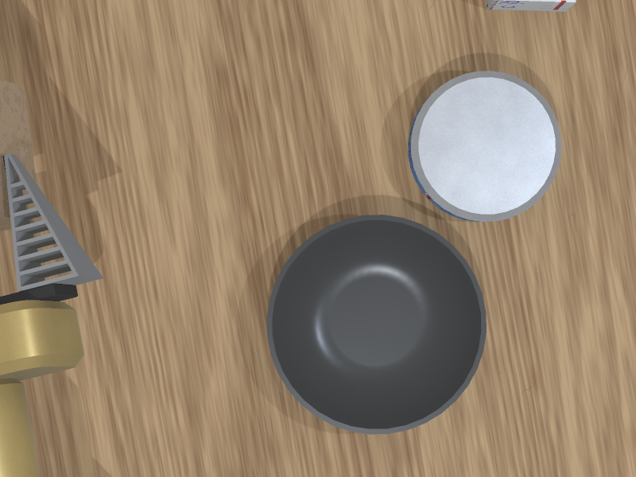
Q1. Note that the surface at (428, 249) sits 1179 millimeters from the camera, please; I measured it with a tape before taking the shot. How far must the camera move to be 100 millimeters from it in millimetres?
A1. 1079 millimeters

